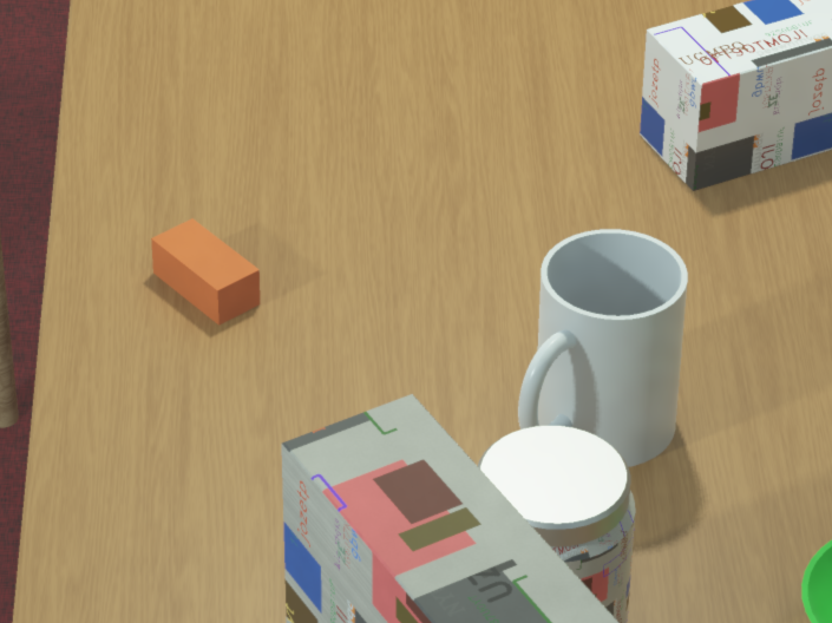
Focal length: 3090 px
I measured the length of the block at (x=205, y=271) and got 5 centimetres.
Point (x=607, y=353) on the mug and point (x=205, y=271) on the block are 19 centimetres apart.
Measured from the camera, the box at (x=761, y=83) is 131 centimetres away.
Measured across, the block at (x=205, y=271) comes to 3 centimetres.
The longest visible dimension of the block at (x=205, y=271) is 5 centimetres.
